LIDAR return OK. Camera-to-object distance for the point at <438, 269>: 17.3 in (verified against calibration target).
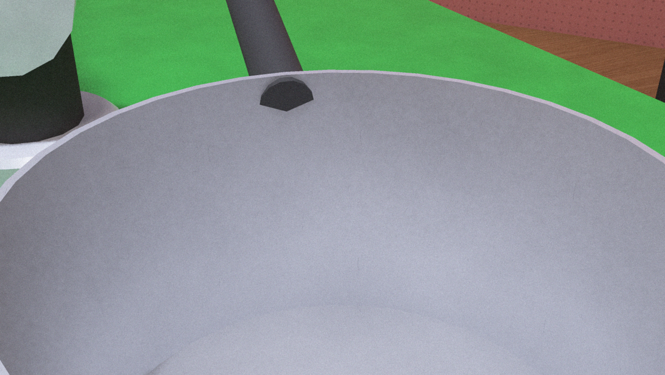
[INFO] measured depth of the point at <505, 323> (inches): 16.8
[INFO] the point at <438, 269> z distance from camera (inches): 17.3
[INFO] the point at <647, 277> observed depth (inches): 12.8
